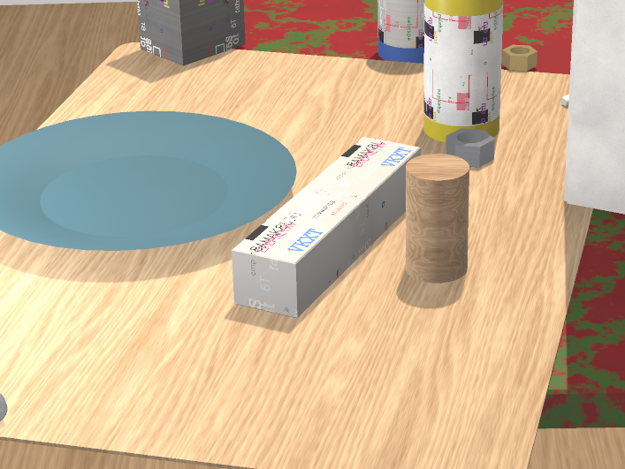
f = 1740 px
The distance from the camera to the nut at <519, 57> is 57.9 in.
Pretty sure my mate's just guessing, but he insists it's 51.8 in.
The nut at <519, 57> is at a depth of 57.9 in.
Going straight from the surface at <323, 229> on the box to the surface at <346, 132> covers 9.8 in.
